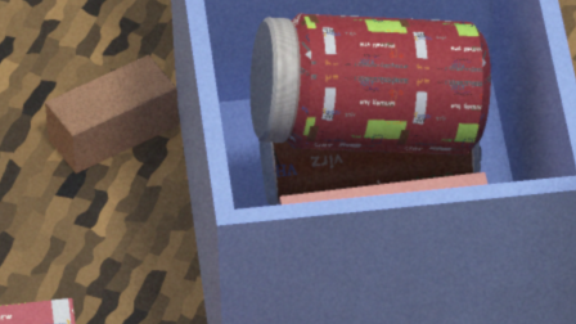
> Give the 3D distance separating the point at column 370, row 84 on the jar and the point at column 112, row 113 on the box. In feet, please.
roughly 0.8 ft
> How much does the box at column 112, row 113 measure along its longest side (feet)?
roughly 0.3 ft
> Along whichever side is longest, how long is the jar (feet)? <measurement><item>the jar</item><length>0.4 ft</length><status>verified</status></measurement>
0.4 ft
